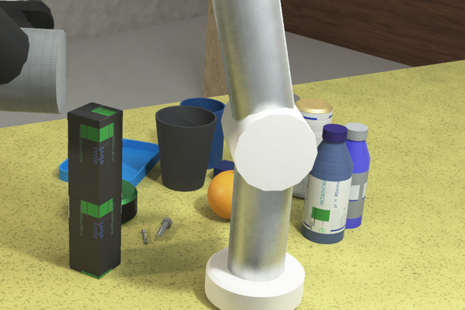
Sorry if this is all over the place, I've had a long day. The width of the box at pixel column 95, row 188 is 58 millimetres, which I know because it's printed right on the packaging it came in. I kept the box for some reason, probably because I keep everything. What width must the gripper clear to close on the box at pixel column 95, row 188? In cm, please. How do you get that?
Actual size ≈ 5.8 cm (your figure)
So the width is 5.8 cm.
